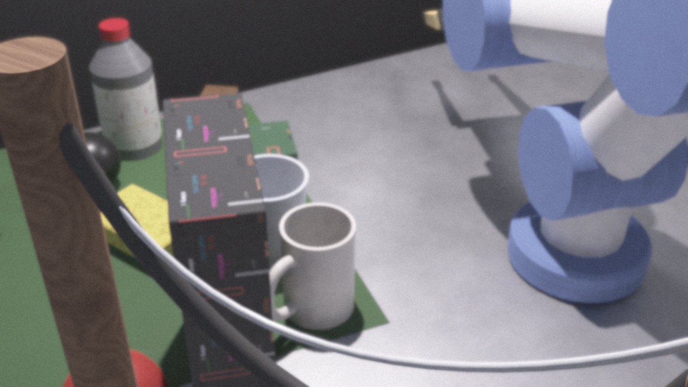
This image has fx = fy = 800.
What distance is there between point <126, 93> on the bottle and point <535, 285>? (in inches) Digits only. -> 19.1
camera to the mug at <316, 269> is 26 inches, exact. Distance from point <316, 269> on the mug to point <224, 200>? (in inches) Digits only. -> 7.2
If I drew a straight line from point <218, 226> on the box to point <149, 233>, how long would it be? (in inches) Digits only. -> 11.8
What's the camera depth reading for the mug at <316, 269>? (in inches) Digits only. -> 26
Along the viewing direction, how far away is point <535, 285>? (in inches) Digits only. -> 29.3
